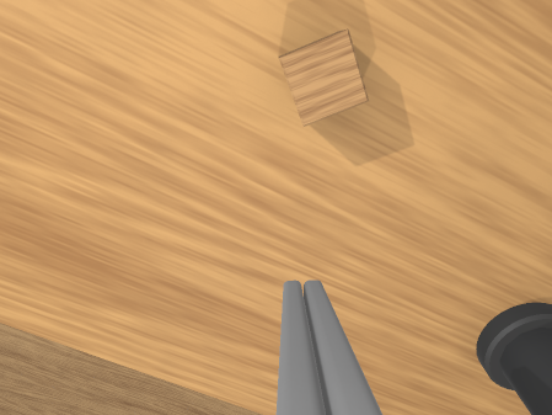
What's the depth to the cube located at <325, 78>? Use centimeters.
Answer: 24.9cm
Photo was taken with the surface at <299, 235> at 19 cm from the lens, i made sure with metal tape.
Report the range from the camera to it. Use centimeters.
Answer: 19cm
